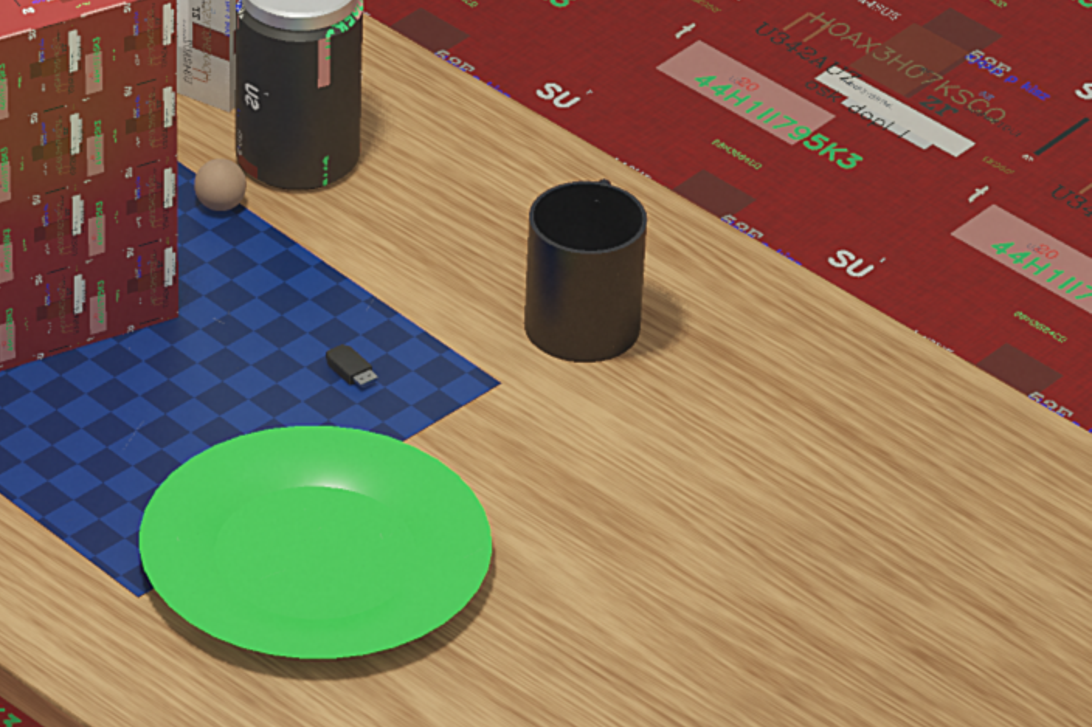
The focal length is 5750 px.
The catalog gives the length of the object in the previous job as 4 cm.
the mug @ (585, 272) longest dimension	12 cm.
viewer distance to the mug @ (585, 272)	384 cm.
